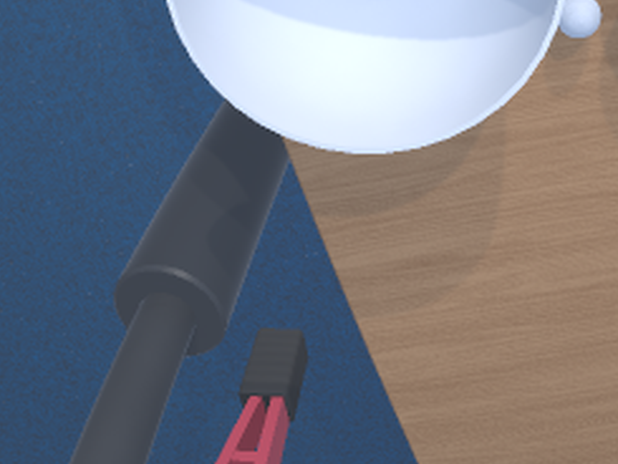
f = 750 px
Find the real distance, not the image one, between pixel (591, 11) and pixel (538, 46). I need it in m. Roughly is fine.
0.06 m

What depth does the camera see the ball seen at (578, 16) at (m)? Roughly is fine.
0.37 m

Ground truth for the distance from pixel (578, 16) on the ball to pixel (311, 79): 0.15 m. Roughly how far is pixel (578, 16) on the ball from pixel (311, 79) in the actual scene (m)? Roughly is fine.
0.15 m

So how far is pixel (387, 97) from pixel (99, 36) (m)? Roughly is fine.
0.92 m

